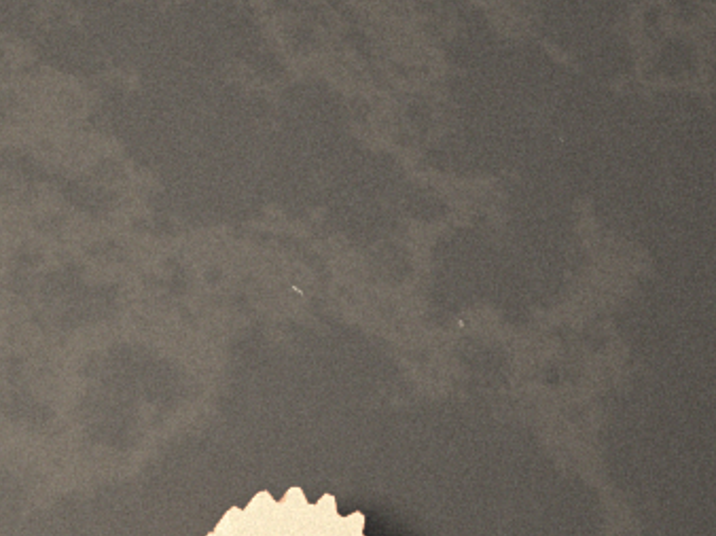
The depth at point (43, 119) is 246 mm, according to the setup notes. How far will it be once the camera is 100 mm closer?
146 mm

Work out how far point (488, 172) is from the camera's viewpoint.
299 mm

